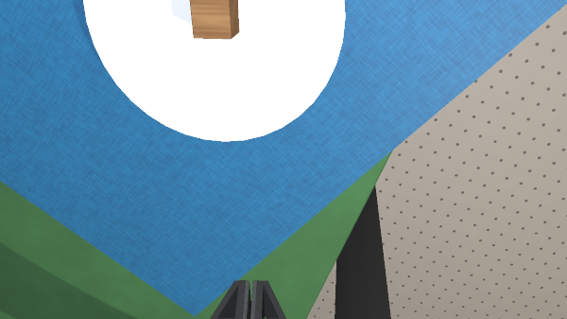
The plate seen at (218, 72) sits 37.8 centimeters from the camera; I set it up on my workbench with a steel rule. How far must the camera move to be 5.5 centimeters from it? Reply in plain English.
Going by the figure you gave, it's 32.3 centimeters.
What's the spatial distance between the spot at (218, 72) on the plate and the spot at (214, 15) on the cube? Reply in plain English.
6.1 centimeters
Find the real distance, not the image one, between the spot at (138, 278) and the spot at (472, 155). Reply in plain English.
103.8 centimeters
